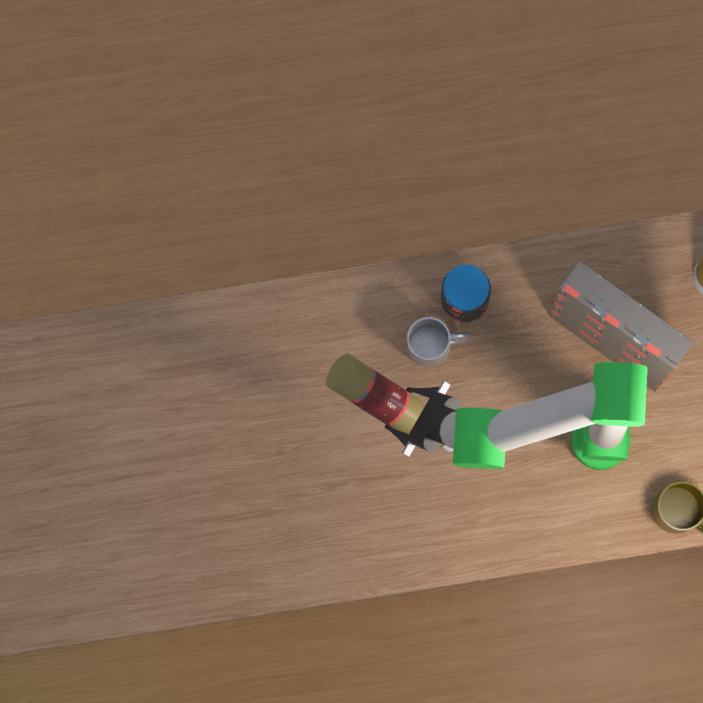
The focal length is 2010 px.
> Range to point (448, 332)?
11 feet.
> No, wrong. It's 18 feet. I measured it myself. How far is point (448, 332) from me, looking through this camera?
18 feet.
